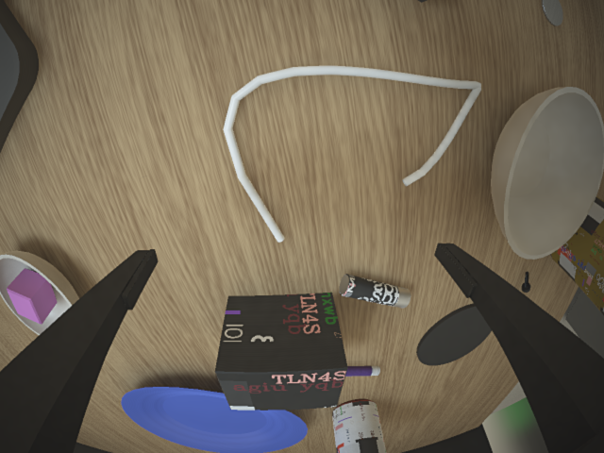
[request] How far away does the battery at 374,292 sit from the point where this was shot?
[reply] 177 millimeters
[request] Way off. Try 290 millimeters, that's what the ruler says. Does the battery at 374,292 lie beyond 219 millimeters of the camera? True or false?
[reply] true
